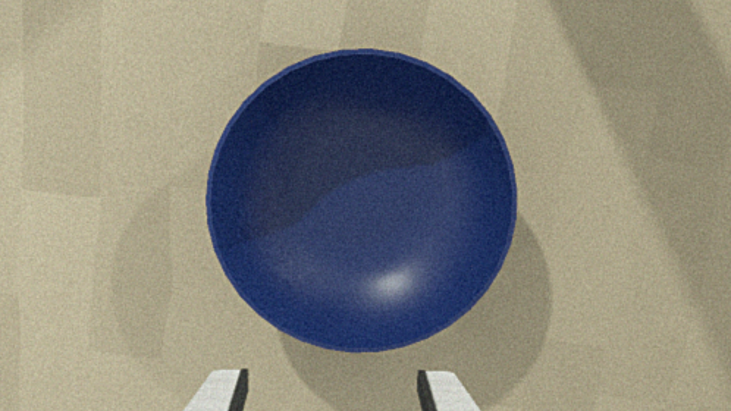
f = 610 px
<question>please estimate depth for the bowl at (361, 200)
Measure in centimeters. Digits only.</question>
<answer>40.1</answer>
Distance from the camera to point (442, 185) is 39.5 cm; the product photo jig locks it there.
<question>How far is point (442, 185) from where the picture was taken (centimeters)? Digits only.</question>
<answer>39.5</answer>
